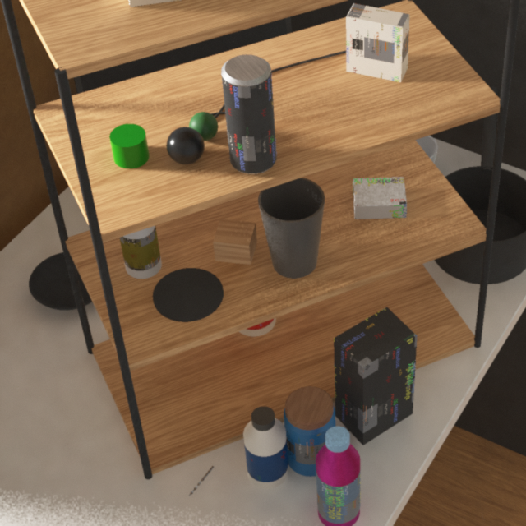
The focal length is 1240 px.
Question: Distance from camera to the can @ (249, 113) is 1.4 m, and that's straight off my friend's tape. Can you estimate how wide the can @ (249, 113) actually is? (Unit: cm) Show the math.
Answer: Depth = 140.0 cm (from the question)
Edge pixels: (226, 116), (272, 112)
Span in the image = sqrt((272 - 226)^2 + (116 - 112)^2) = 46 px
Physical span = depth * span in the image / focal length = 140.0 * 46 / 1240 = 5.2 cm
